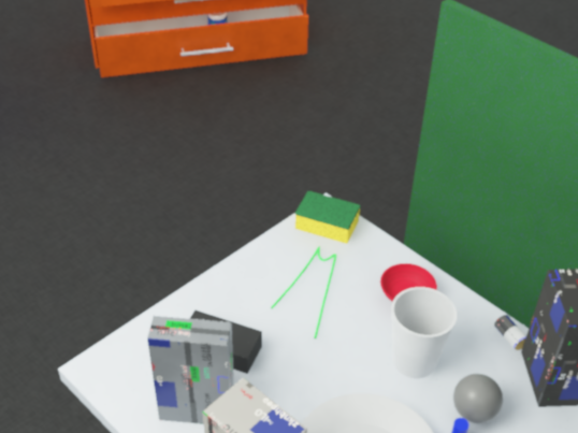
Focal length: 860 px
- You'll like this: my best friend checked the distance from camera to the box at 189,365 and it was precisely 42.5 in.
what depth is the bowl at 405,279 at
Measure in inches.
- 53.6 in
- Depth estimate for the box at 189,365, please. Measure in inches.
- 42.5 in
